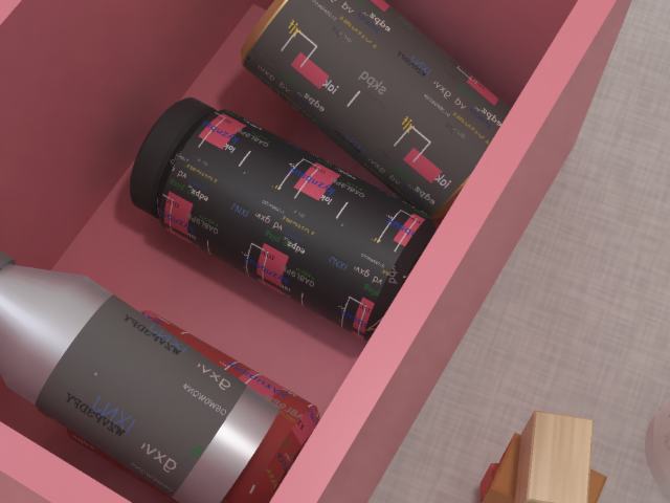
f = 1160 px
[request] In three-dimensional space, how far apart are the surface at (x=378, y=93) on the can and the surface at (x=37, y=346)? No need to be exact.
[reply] Estimated: 8 inches.
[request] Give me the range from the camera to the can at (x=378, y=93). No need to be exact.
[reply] Maybe 20 inches.
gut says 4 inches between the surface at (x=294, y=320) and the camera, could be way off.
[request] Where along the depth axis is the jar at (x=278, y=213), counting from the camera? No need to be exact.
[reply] I'd estimate 20 inches.
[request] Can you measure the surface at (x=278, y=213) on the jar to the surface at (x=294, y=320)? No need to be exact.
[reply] About 3 inches apart.
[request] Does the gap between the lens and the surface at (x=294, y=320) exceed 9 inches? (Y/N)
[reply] Y.
